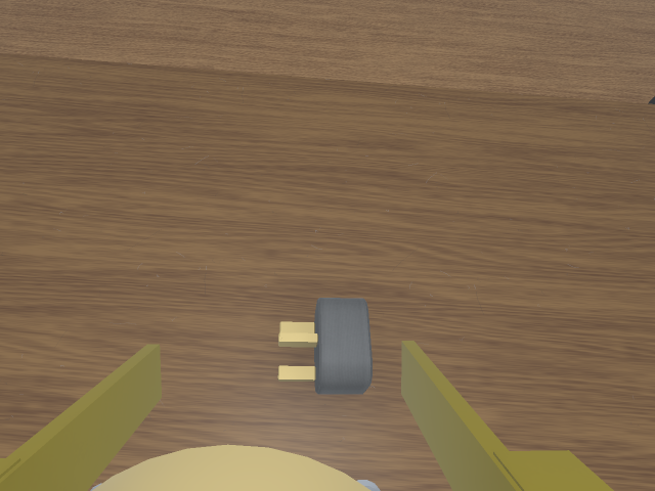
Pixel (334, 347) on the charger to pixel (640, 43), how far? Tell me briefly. Around 2054 millimeters, point to point.
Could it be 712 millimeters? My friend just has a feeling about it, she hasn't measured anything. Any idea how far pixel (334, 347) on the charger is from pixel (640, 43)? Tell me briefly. Roughly 2054 millimeters.
